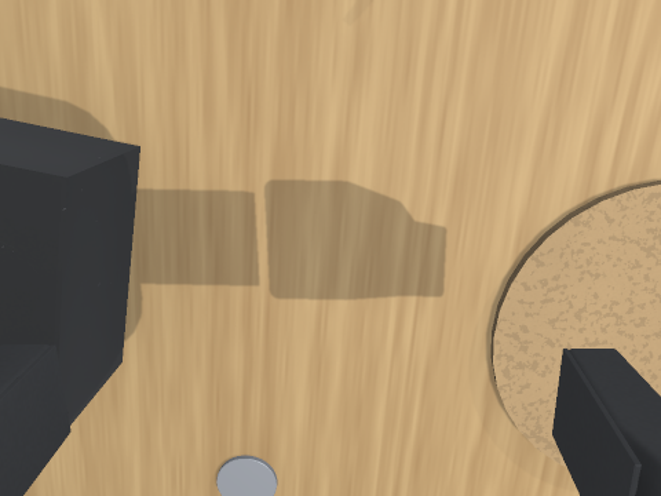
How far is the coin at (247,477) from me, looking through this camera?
20.5 centimeters.
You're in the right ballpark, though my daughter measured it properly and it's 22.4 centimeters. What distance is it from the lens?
22.4 centimeters.
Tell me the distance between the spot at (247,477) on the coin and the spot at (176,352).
5.4 centimeters.
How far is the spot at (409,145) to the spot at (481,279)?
4.9 centimeters.
